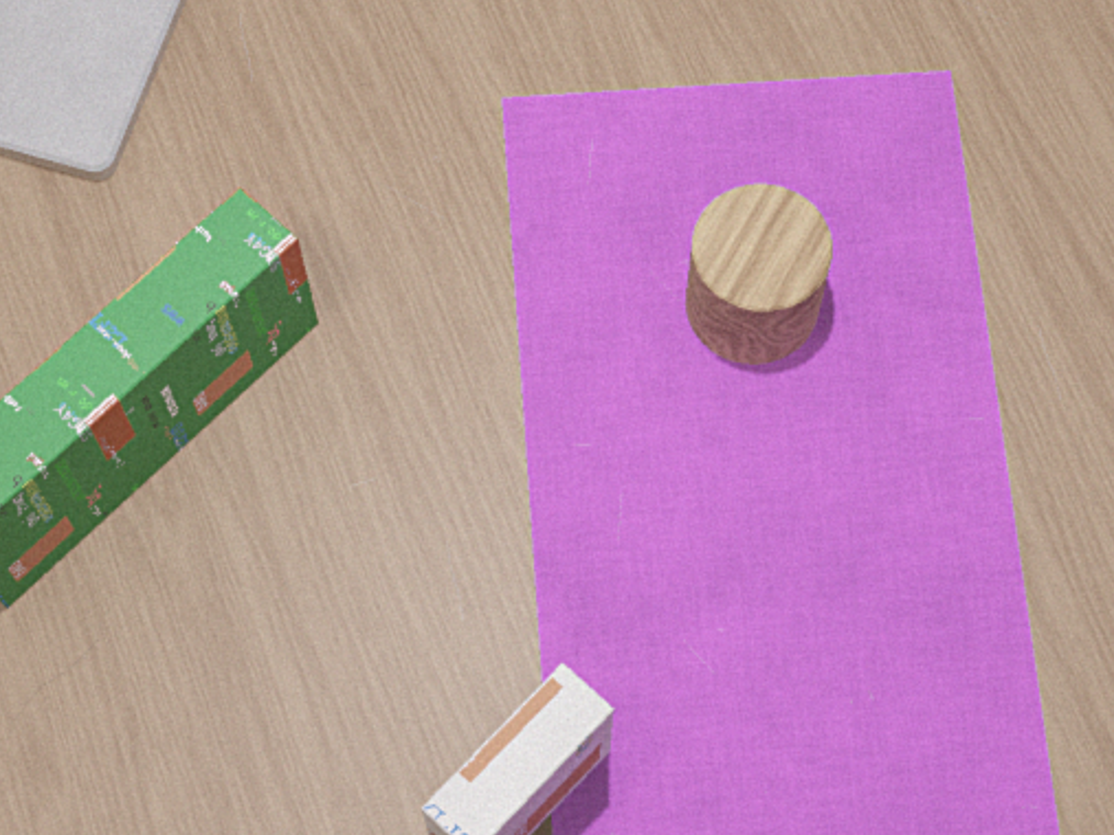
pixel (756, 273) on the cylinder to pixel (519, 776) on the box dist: 23.6 centimeters
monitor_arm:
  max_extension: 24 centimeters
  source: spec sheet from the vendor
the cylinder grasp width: 5.5 centimeters
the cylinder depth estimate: 92.3 centimeters
